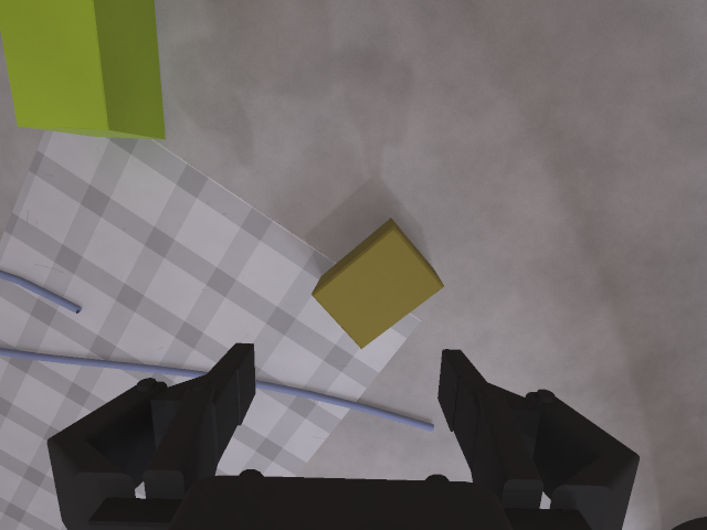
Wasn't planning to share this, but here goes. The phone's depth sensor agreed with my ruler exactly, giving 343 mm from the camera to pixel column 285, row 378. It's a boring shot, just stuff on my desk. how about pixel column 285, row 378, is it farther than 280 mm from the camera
Yes
